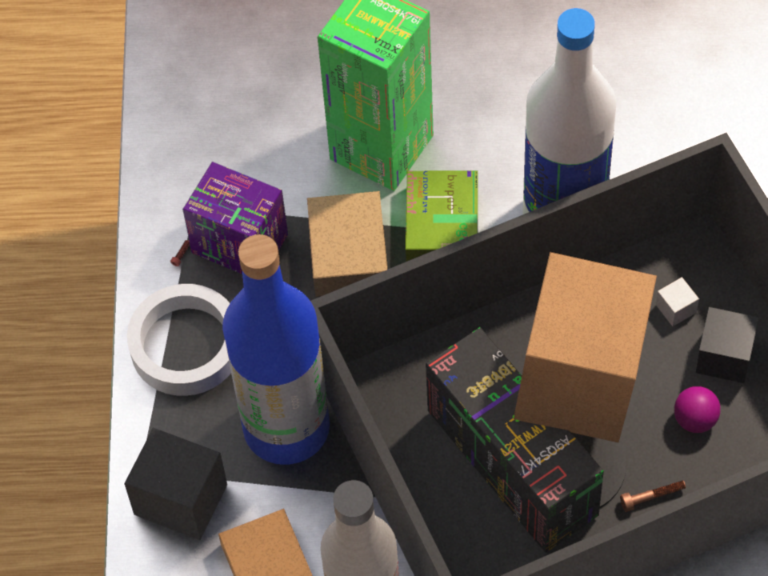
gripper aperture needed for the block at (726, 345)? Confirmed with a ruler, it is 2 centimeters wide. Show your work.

Actual span = 2.0 cm (given)
So the width is 2.0 cm.
